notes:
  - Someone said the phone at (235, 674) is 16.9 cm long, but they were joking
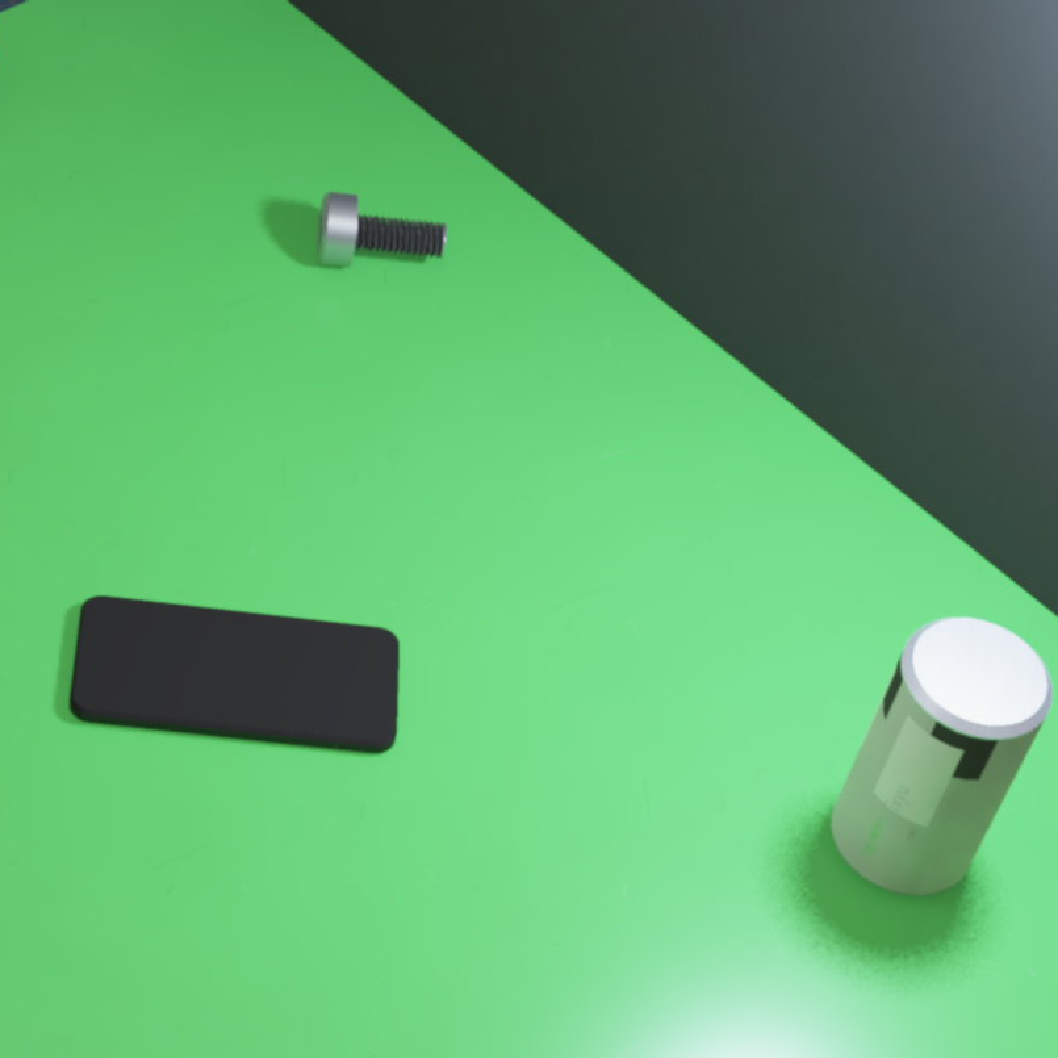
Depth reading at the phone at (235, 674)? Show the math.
Actual span ≈ 14.6 cm
Edge pixels: (75, 656), (397, 692)
Span in pixels = sqrt((397 - 75)^2 + (692 - 656)^2) = 324 px
Focal length ≈ 2830 px
Depth = focal length * actual span / span in pixels = 2830 * 14.6 / 324 = 127.5 cm
